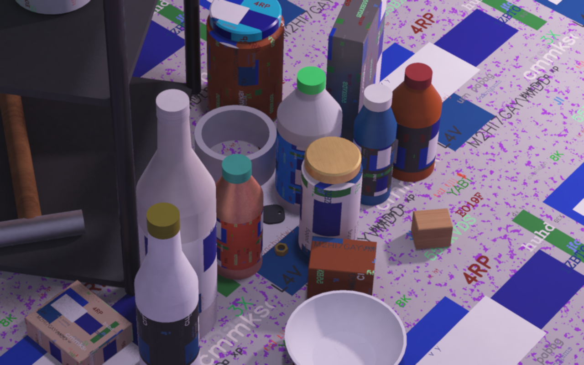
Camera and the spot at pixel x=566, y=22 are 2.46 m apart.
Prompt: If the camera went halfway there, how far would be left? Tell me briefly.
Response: That comes to 1.23 m.

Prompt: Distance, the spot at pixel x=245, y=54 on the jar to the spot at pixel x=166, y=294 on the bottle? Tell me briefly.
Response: I get 0.47 m.

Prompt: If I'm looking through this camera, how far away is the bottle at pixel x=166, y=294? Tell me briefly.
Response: The camera is 1.81 m from the bottle at pixel x=166, y=294.

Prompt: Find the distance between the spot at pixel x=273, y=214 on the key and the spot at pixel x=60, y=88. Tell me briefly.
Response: Straight line: 0.43 m.

